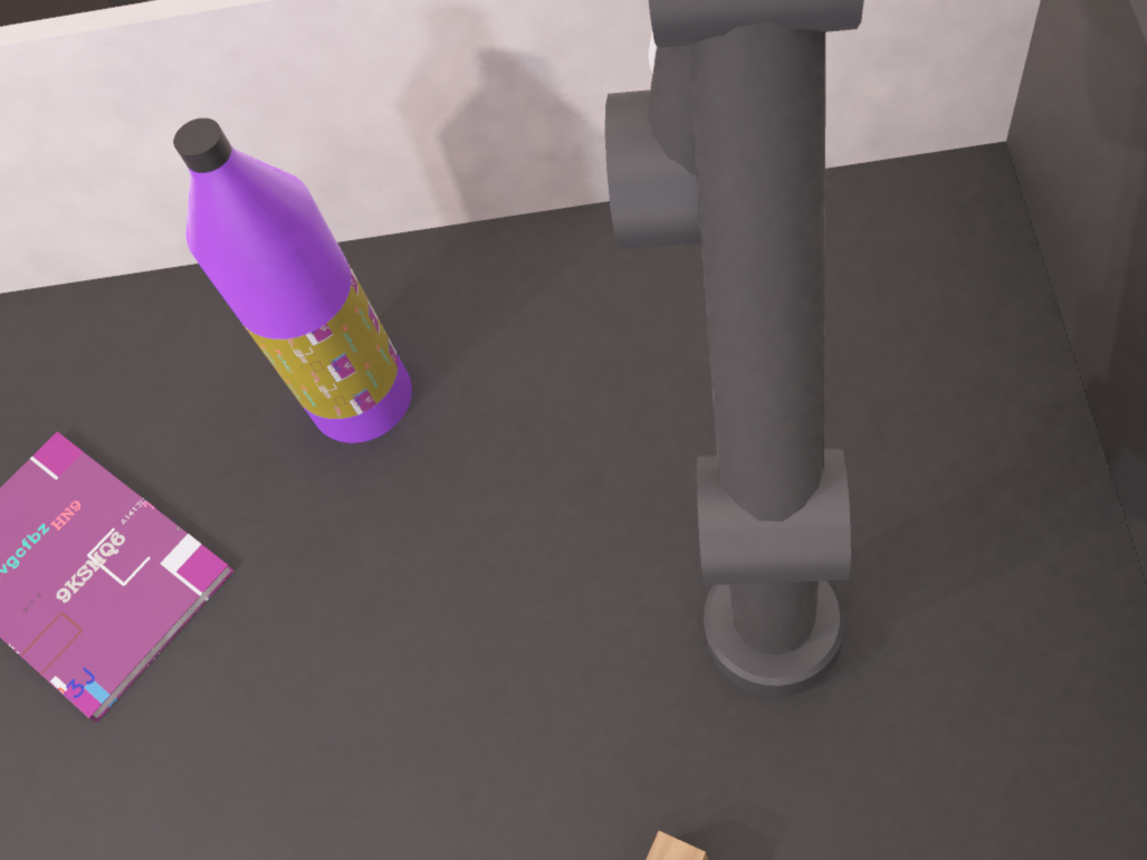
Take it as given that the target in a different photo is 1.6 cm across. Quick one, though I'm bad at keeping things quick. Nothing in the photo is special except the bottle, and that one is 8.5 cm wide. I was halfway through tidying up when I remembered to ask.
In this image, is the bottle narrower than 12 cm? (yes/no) Yes.
